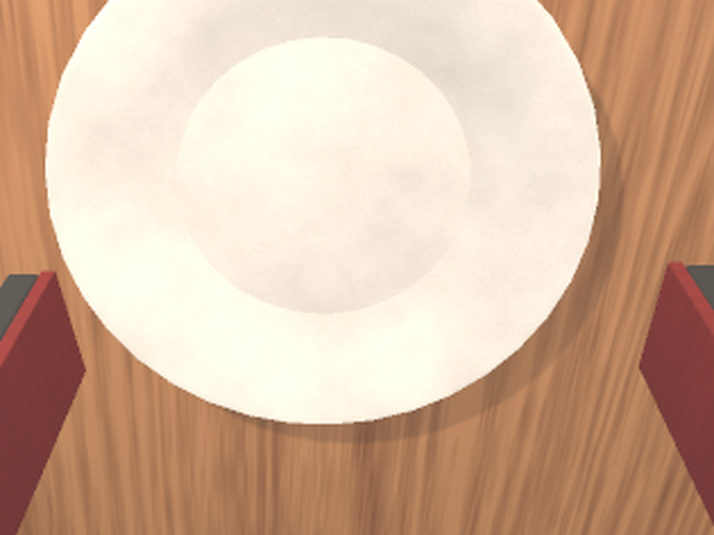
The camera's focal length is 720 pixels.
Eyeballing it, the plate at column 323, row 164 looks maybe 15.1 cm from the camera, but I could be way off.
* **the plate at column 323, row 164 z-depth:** 28.9 cm.
